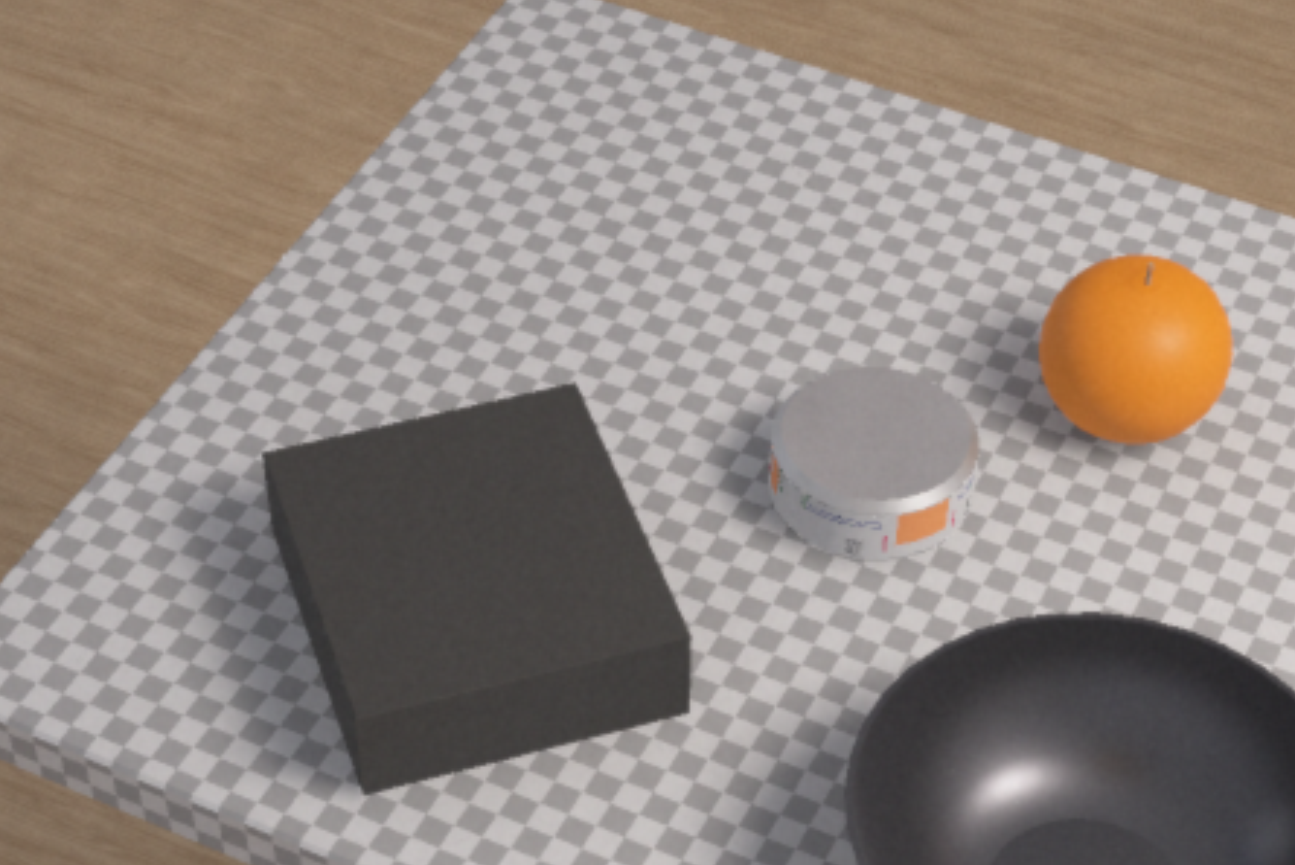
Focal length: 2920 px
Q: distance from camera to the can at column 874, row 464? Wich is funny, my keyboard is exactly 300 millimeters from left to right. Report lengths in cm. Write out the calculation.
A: Actual span ≈ 8.3 cm
Endpoints: (769, 464), (976, 464)
Span in the image = 976 - 769 = 207 px
Depth = focal length * actual span / span in the image = 2920 * 8.3 / 207 = 117.1 cm
